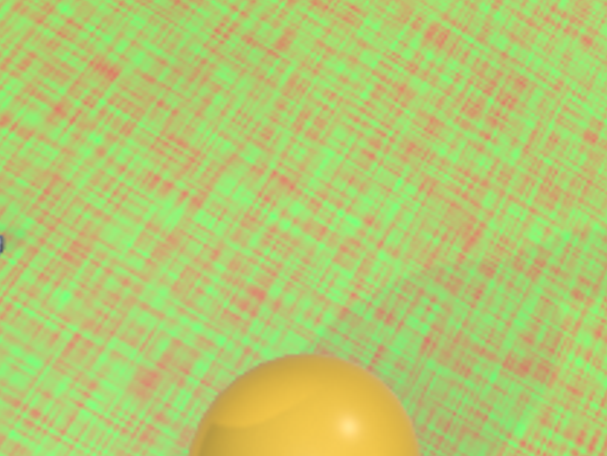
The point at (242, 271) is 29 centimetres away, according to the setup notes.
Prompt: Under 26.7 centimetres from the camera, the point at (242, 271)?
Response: No

